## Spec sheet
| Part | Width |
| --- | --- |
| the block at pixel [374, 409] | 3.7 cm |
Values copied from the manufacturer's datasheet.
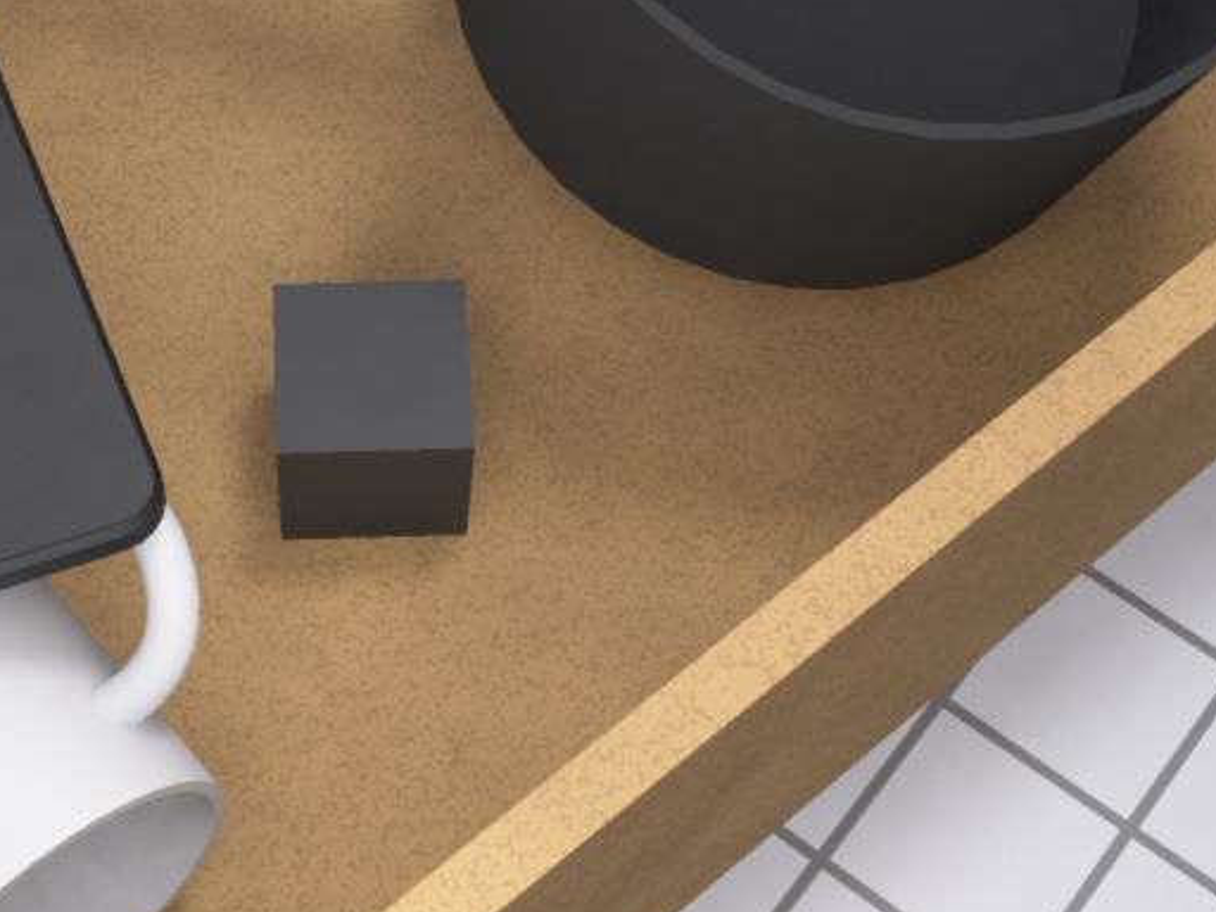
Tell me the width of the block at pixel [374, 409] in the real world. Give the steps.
Real size ≈ 3.7 cm (given)
So the width is 3.7 cm.
